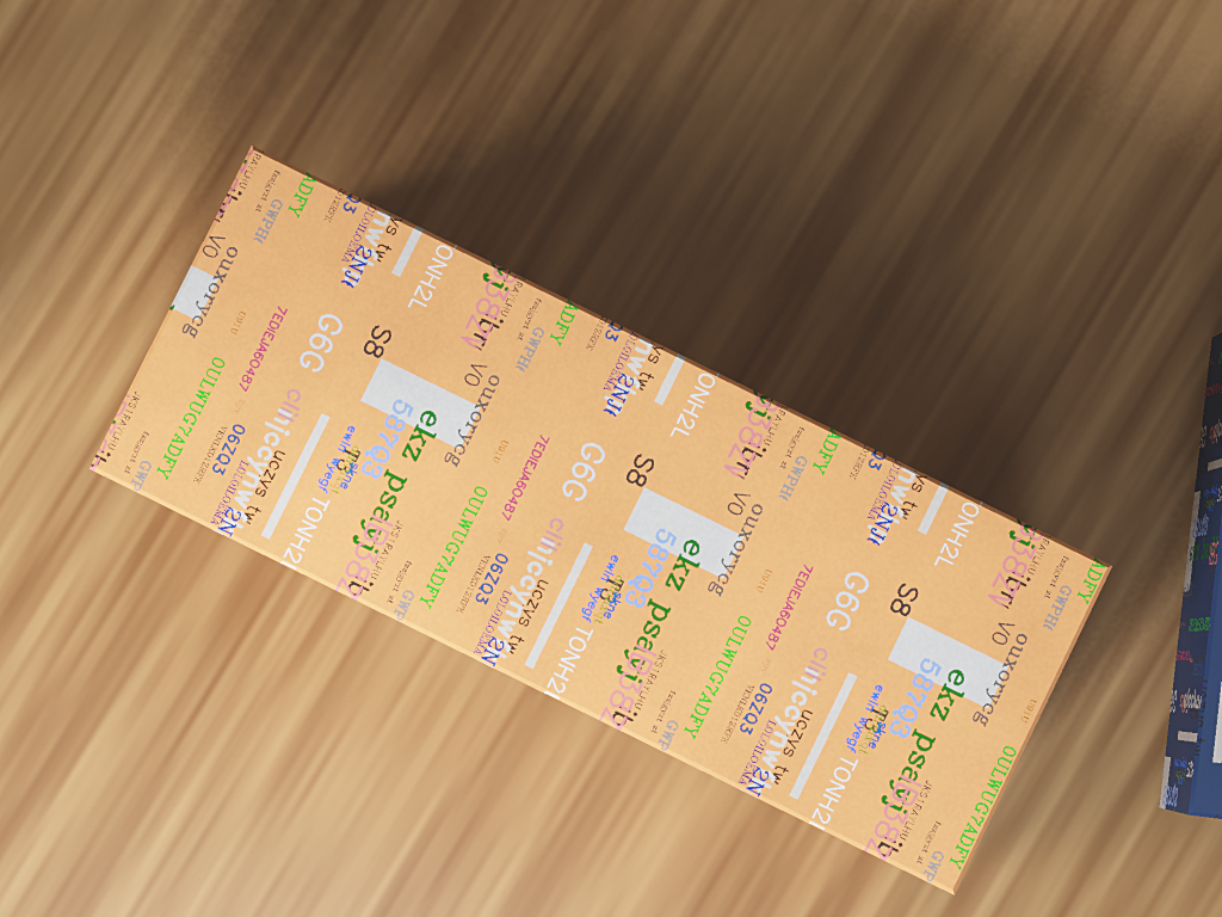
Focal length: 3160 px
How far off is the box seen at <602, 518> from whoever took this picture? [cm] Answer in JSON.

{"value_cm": 57.5}

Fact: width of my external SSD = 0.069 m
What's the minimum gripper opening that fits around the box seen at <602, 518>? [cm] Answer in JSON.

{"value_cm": 6.6}

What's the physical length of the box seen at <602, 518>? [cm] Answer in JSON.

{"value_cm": 17.5}

